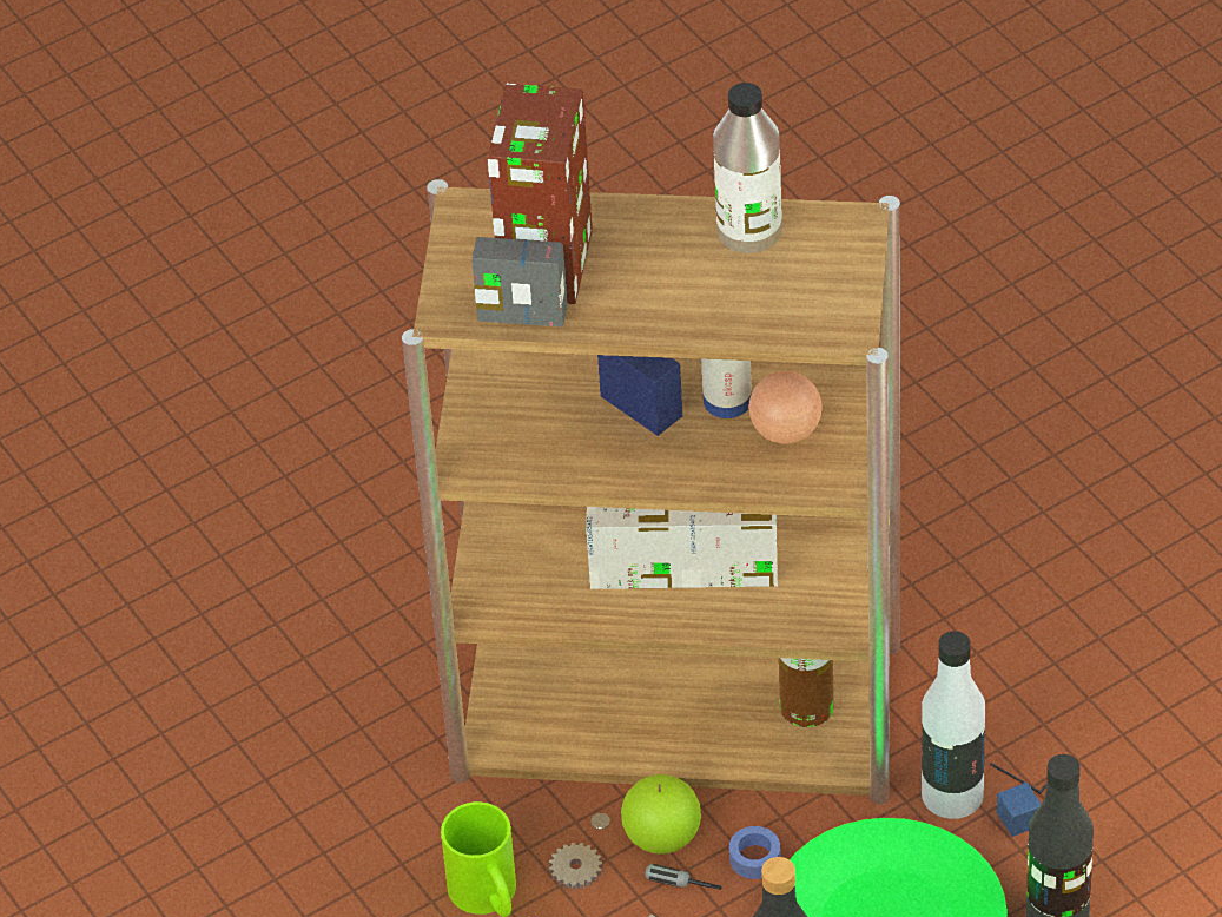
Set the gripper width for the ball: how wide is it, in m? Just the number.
0.06
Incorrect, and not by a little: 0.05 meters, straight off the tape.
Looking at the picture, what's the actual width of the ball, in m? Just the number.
0.05
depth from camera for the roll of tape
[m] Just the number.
3.66
